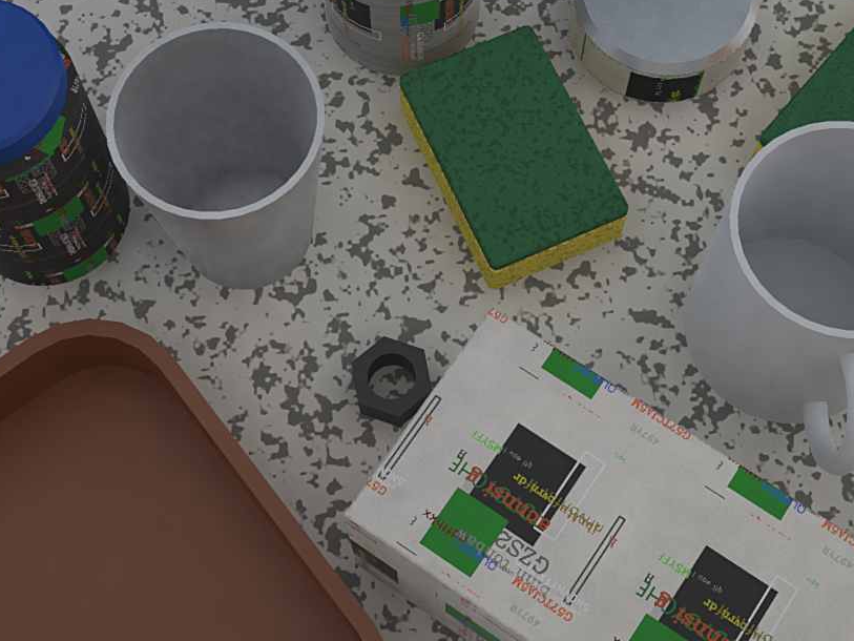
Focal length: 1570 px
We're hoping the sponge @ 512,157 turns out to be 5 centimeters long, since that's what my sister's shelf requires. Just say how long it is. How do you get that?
Depth: about 70.3 cm
Endpoints: (461, 51), (565, 260)
Apparent size = sqrt((565 - 461)^2 + (260 - 51)^2) = 233 px
Actual size = depth * apparent size / focal length = 70.3 * 233 / 1570 = 10.4 cm
